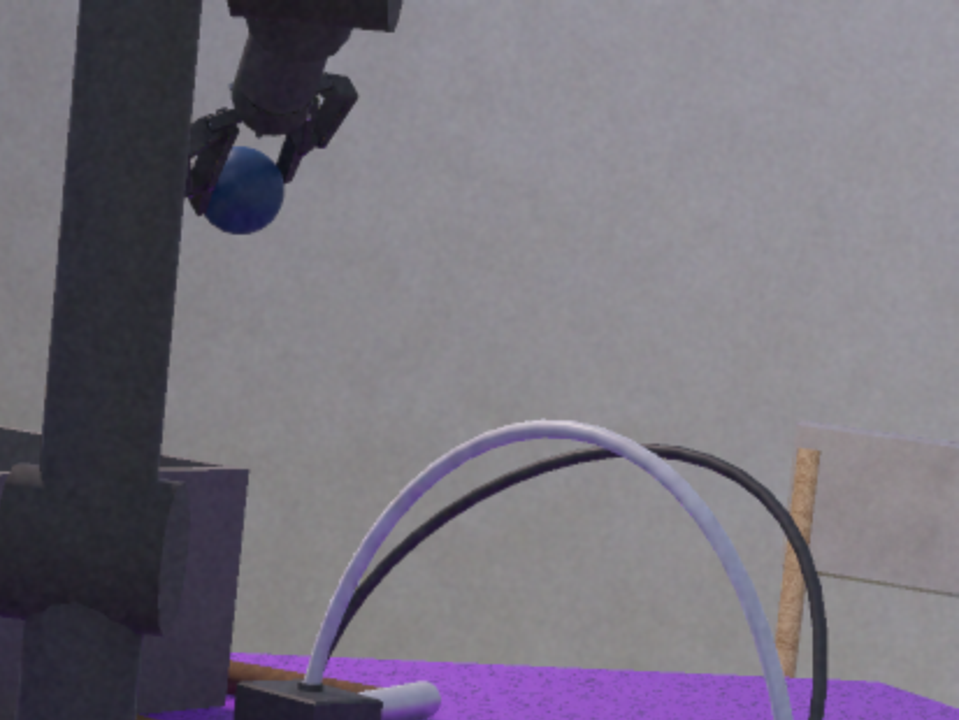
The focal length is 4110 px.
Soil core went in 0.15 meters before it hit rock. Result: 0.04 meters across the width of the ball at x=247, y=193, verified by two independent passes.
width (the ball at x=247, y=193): 0.04 meters
